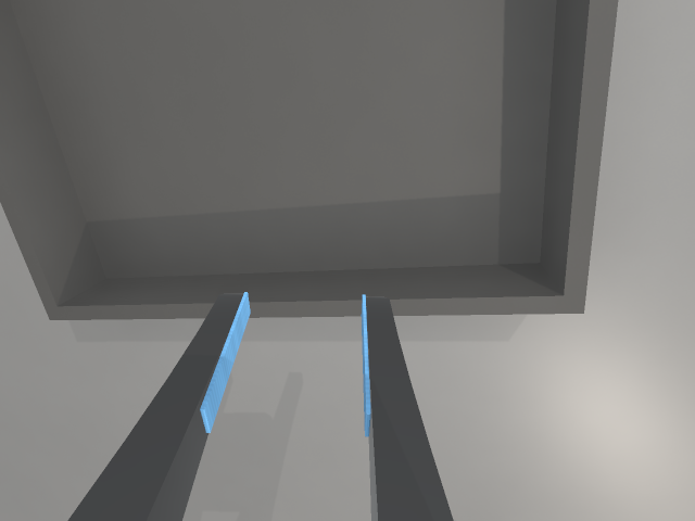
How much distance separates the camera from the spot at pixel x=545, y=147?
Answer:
15.9 cm
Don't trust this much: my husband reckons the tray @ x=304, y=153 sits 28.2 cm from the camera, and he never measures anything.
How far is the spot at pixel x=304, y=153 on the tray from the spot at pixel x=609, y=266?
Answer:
14.1 cm
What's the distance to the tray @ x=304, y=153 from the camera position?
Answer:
17.7 cm
